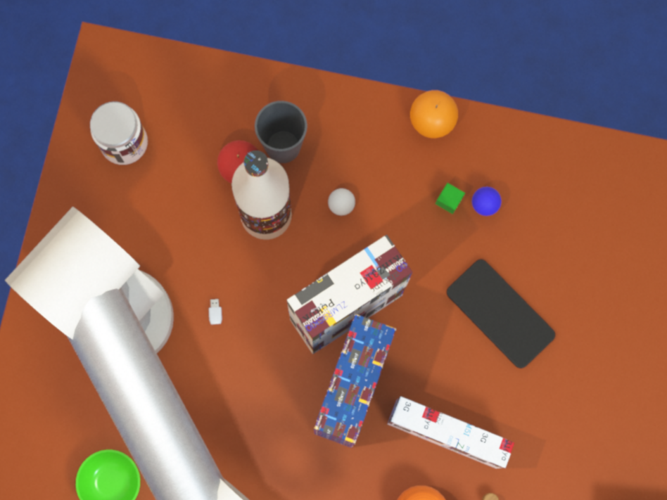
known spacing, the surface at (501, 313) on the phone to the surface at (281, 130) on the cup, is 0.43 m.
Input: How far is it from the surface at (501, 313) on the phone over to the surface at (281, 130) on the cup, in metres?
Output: 0.43 m.
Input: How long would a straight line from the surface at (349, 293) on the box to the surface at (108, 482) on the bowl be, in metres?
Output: ~0.47 m.
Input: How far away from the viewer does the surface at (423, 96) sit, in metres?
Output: ~1.77 m.
